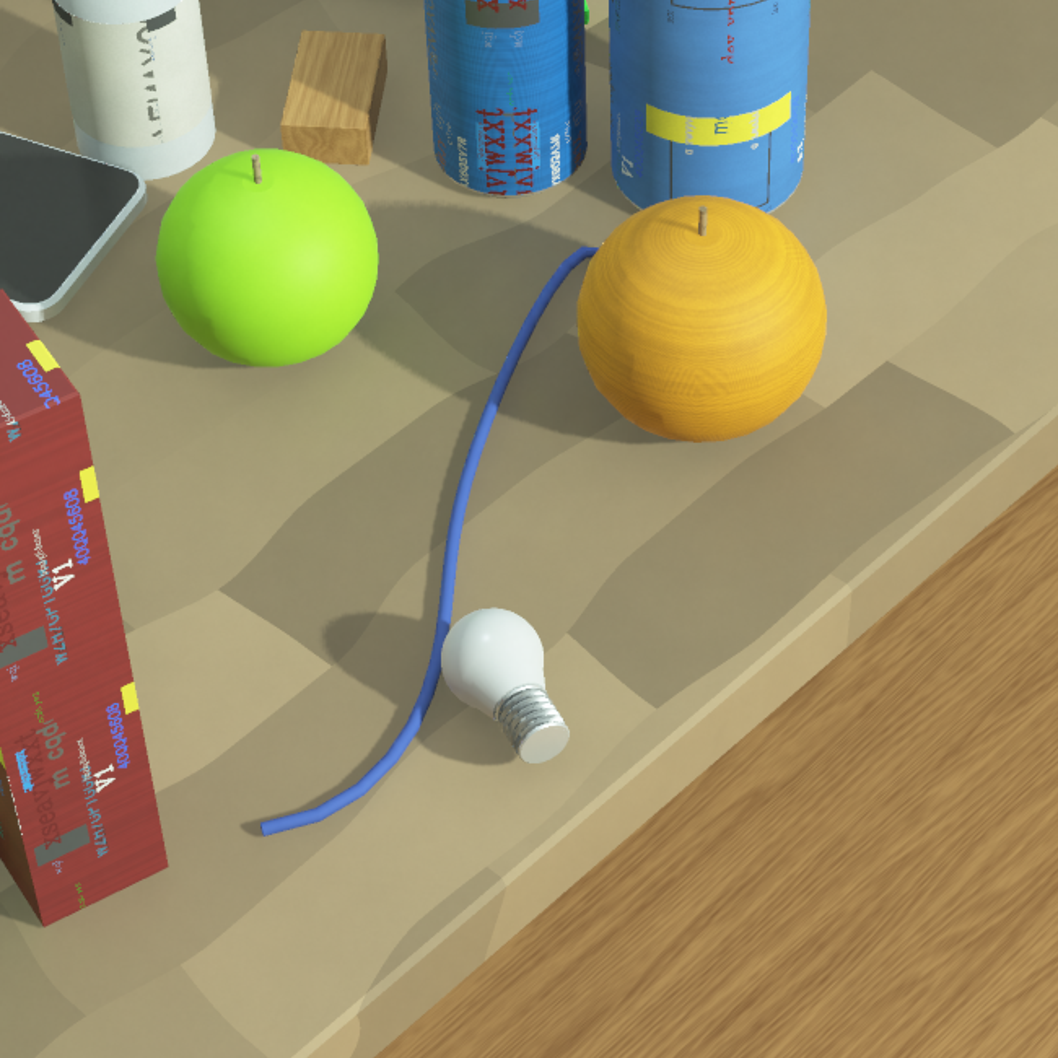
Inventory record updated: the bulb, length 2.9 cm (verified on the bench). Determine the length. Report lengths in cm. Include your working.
Physical size = 2.9 cm (your figure)
No estimate is needed, so the answer is 2.9 cm.
